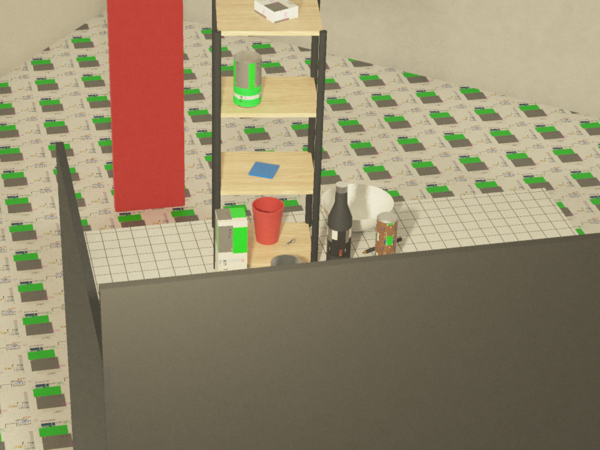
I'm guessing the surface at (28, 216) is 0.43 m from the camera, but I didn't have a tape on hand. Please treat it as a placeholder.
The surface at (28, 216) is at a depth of 5.9 m.
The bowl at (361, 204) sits 4.16 m from the camera.
